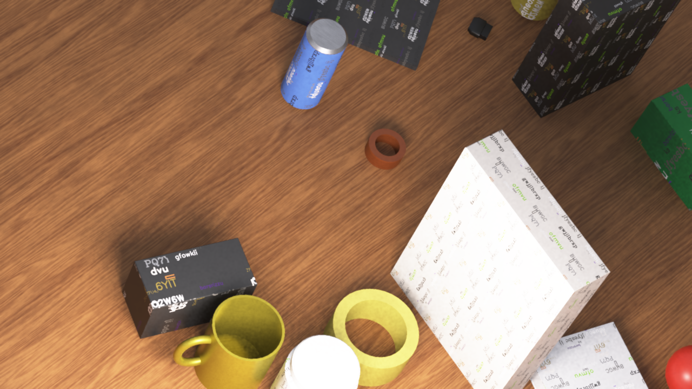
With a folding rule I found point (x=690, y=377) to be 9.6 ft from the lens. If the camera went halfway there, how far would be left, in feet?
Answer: It works out to 4.8 ft.
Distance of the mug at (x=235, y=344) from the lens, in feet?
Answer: It's 9.3 ft away.
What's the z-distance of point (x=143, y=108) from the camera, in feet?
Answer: Depth: 9.8 ft.
